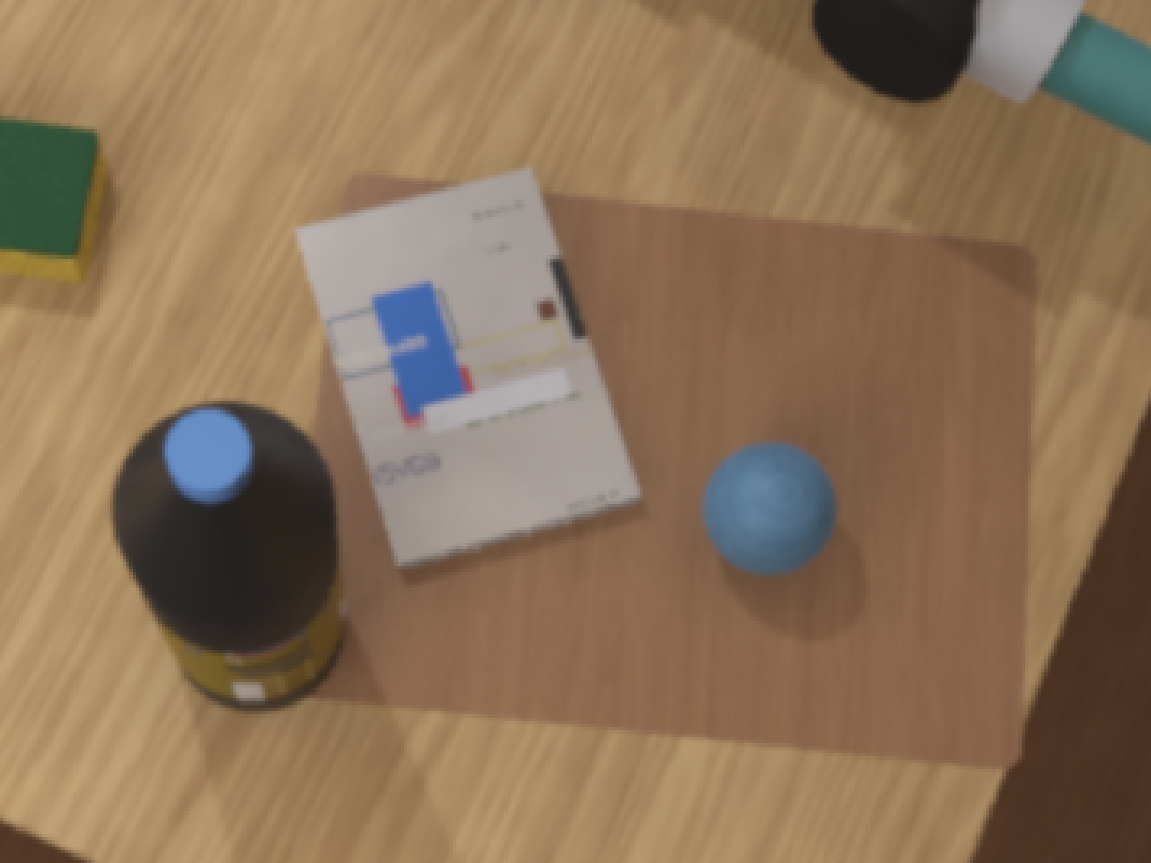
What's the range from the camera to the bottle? 750 mm
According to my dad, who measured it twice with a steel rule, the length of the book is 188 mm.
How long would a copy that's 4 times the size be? 752 mm
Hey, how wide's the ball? 64 mm
